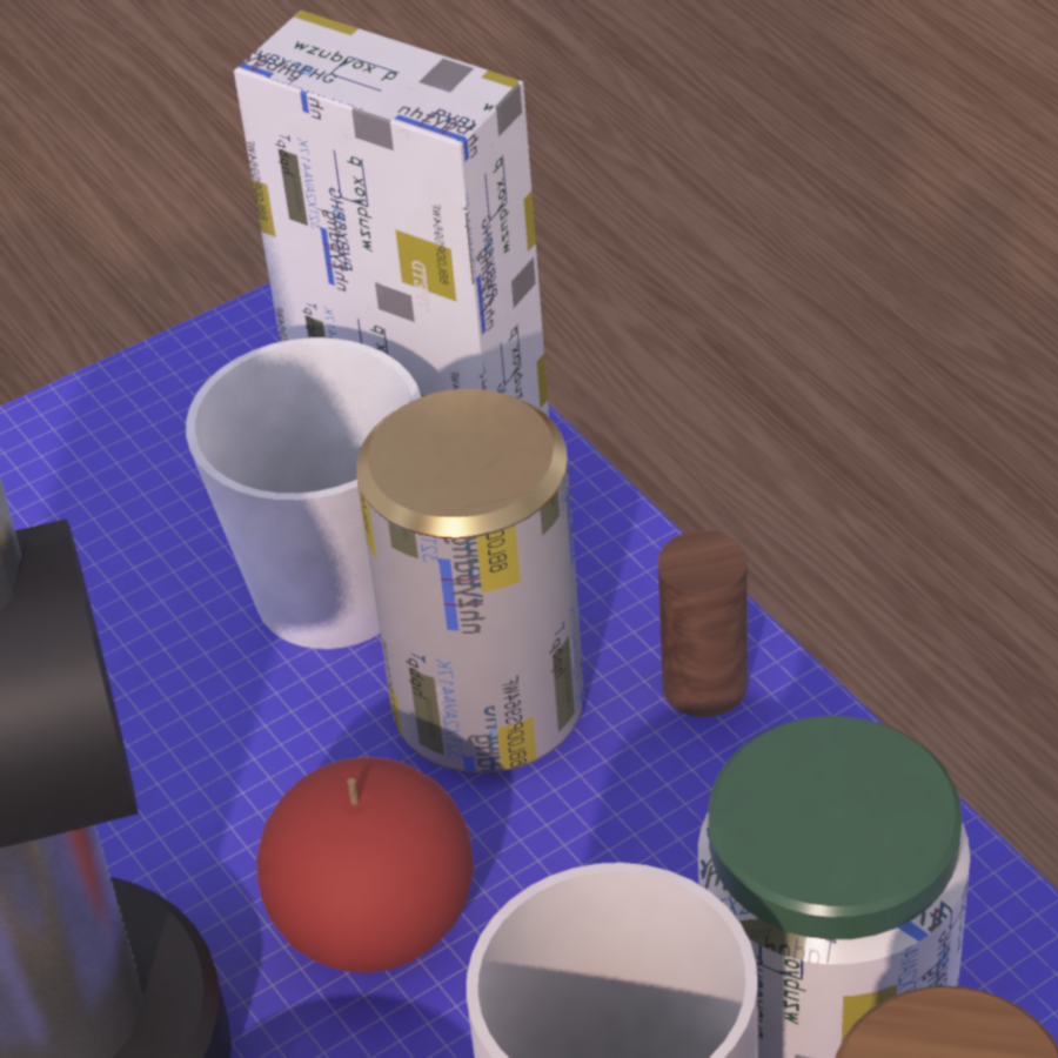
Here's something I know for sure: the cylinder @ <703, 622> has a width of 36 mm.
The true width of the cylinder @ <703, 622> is 36 mm.
